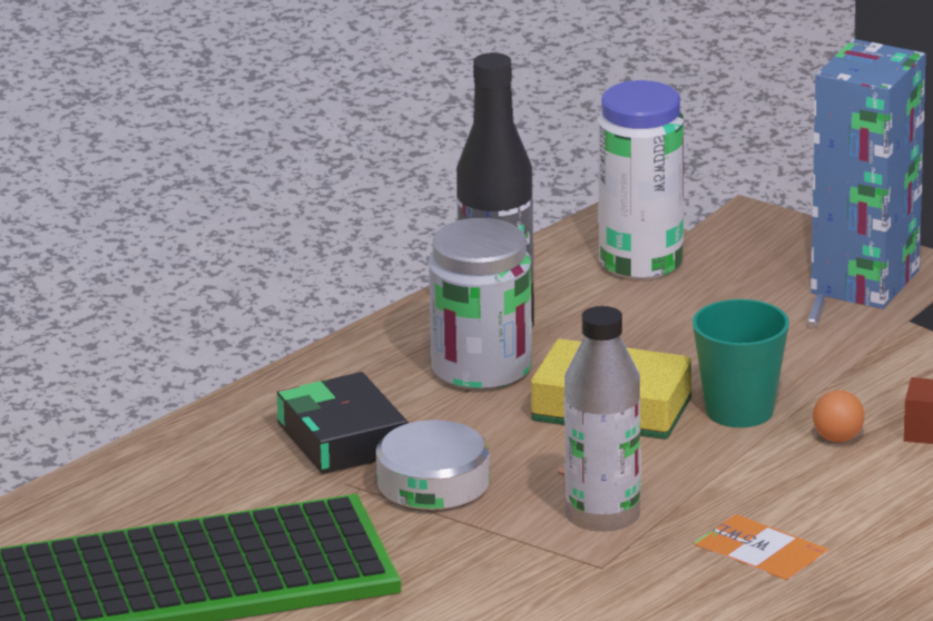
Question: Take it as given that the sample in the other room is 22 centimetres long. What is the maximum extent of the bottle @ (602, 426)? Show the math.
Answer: Distance from the camera ≈ 368.3 cm
Edge pixels: (602, 306), (602, 531)
Size in the image = 531 - 306 = 225 px
Focal length ≈ 5000 px
Real size = distance from the camera × size in the image / focal length = 368.3 × 225 / 5000 = 16.6 cm
